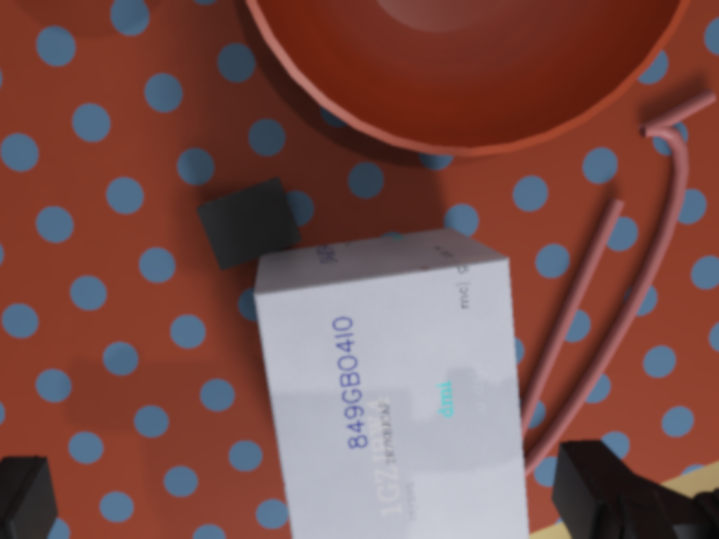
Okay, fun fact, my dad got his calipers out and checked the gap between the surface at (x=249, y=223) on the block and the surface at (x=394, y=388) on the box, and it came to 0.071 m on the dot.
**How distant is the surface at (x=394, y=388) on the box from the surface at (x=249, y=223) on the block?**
Using the given value, 0.071 m.

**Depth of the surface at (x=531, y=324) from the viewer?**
Depth: 0.236 m.

